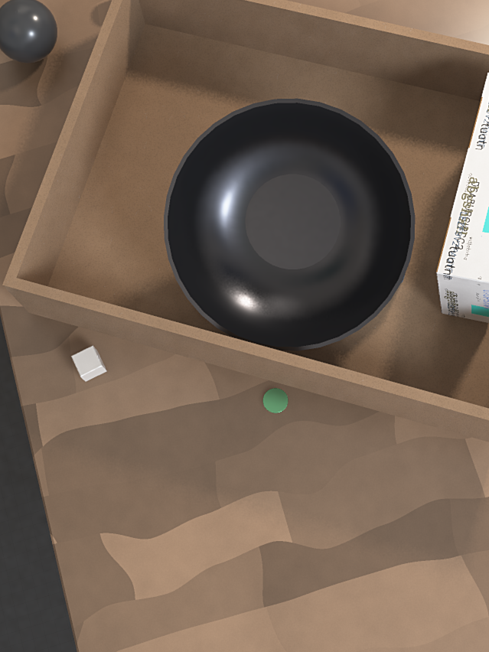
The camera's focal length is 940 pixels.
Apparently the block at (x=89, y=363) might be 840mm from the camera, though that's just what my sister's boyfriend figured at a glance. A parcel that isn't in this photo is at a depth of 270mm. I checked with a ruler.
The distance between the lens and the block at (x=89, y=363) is 768mm.
